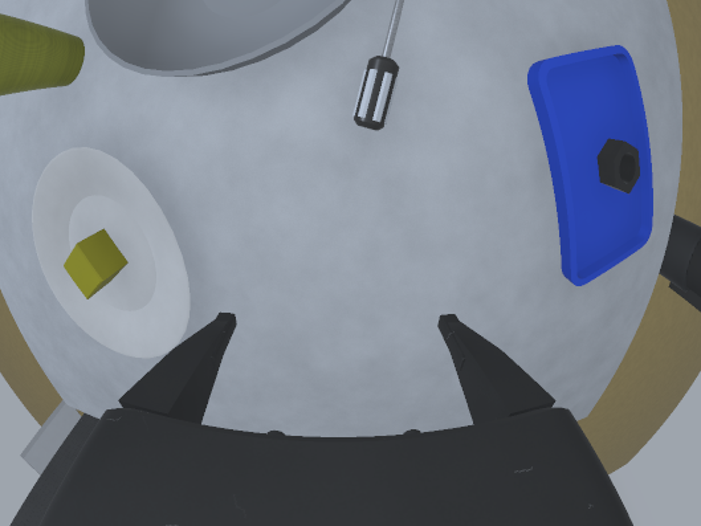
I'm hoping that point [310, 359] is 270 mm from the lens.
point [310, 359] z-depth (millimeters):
254
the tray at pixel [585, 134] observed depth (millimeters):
168
